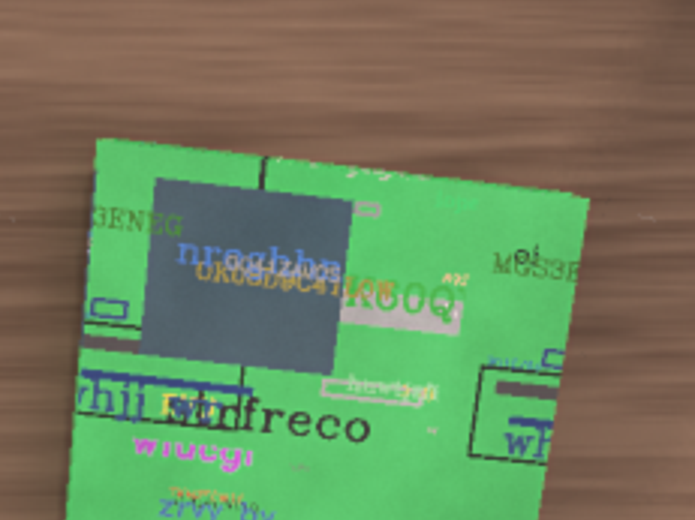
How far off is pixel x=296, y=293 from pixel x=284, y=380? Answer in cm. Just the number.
2.7
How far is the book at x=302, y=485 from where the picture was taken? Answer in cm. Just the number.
32
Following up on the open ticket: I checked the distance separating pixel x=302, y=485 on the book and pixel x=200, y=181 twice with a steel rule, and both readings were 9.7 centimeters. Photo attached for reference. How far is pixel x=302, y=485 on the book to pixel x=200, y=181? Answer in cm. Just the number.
9.7
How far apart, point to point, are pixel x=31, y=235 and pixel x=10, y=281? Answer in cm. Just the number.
1.6
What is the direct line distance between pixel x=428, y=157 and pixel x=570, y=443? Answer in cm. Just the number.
10.4
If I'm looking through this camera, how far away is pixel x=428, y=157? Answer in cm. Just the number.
32.8
